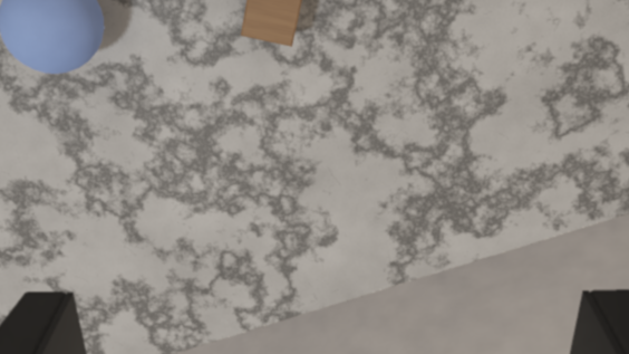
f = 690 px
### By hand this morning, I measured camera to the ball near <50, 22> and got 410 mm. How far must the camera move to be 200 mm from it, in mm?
210

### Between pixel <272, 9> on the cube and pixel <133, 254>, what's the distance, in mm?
240

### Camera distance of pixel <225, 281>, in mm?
569

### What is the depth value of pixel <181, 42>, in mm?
477

